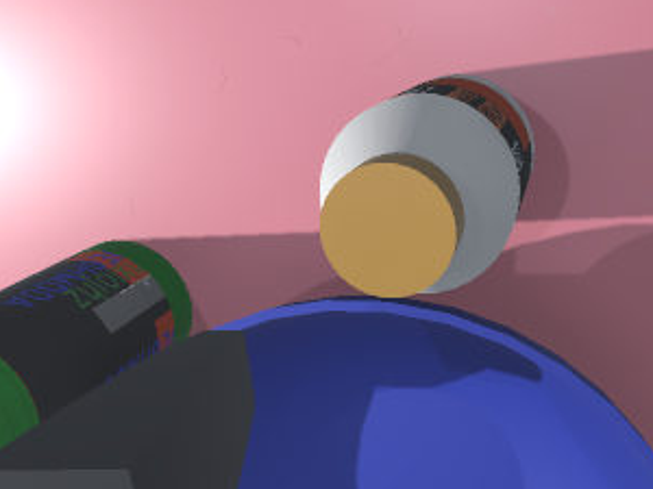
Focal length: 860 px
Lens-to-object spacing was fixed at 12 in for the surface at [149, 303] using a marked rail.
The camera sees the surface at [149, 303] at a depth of 12 in.
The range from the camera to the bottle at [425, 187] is 7.1 in.
